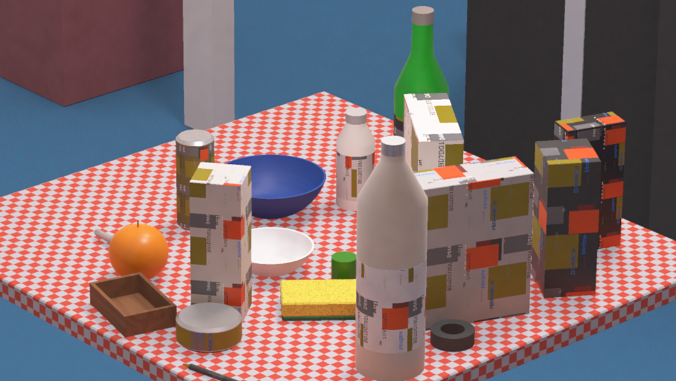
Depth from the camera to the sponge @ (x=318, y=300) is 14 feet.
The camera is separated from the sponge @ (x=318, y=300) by 14 feet.
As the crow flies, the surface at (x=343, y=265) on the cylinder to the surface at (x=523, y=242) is 0.8 feet.
